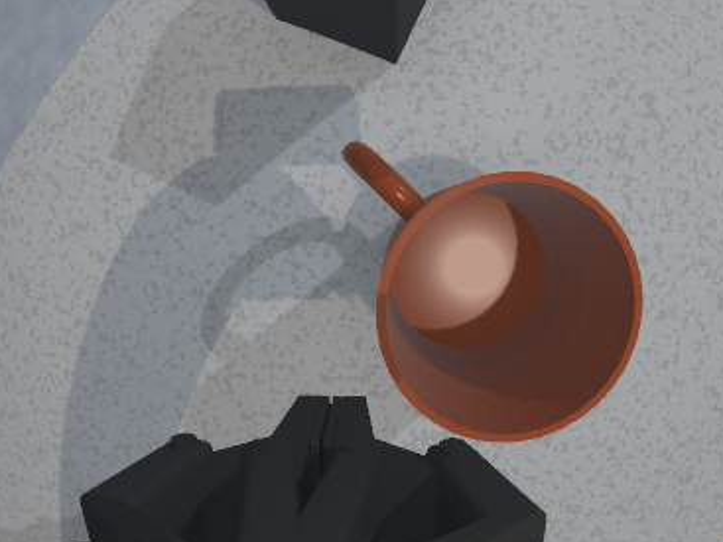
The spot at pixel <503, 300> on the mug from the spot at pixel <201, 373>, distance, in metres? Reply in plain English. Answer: The distance from the spot at pixel <503, 300> on the mug to the spot at pixel <201, 373> is 0.171m.
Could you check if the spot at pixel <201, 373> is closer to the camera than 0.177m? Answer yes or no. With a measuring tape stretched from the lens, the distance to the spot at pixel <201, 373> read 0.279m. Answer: no
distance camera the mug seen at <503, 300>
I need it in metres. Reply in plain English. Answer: The camera sees the mug seen at <503, 300> at a depth of 0.259m.
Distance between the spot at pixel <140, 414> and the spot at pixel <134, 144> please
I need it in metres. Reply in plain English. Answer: Measured point to point, the spot at pixel <140, 414> and the spot at pixel <134, 144> are 0.16m apart.
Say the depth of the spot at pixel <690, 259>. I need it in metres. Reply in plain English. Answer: The range from the camera to the spot at pixel <690, 259> is 0.253m.
